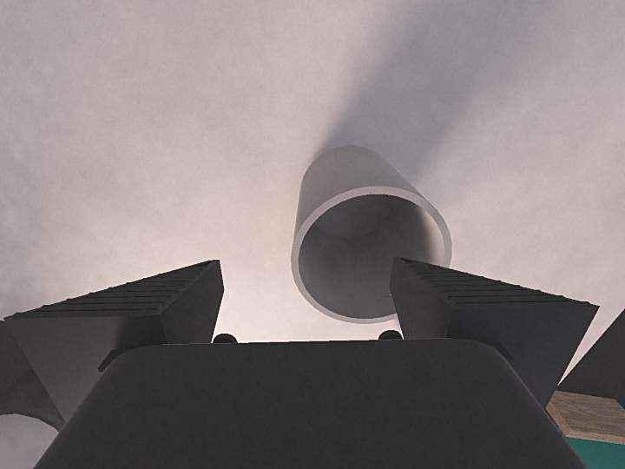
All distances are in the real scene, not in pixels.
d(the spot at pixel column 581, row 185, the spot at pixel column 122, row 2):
0.29 metres
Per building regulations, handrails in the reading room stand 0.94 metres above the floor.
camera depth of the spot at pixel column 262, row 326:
0.25 metres
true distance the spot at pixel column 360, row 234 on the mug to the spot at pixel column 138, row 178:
0.15 metres
